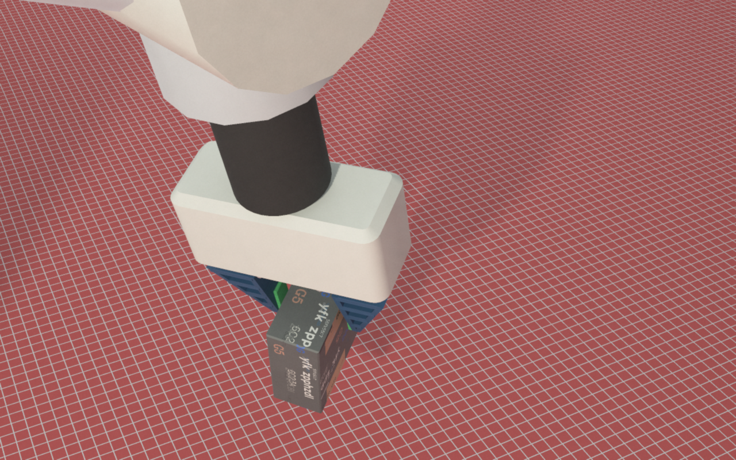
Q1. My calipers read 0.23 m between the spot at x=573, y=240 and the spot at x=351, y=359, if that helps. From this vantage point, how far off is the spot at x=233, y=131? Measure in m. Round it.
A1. 0.41 m

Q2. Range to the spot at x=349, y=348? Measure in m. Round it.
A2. 0.57 m

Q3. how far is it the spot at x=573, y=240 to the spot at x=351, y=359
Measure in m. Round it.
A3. 0.23 m

